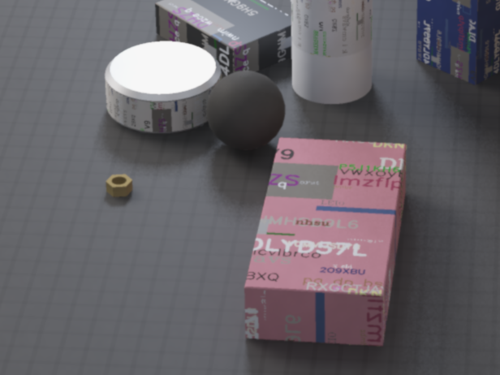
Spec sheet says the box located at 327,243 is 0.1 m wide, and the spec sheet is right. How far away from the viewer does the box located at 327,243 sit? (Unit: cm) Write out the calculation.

Physical span: about 10.0 cm (from the question)
Endpoints: (258, 231), (396, 251)
Apparent span = sqrt((396 - 258)^2 + (251 - 231)^2) = 139 px
Focal length: about 2560 px
Depth = focal length * physical span / apparent span = 2560 * 10.0 / 139 = 184.2 cm
